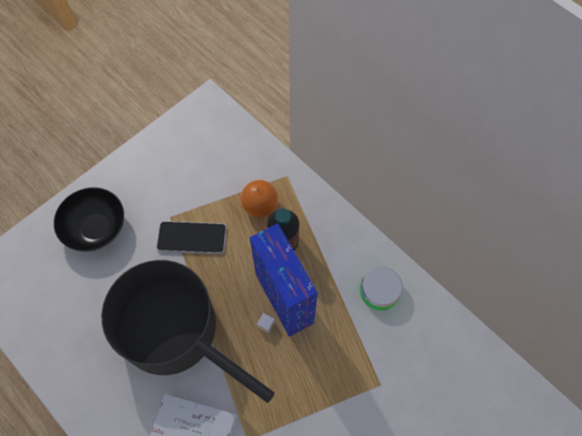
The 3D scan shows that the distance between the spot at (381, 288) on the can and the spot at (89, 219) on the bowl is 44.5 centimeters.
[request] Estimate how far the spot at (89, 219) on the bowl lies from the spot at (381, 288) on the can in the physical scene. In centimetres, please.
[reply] 44.5 centimeters
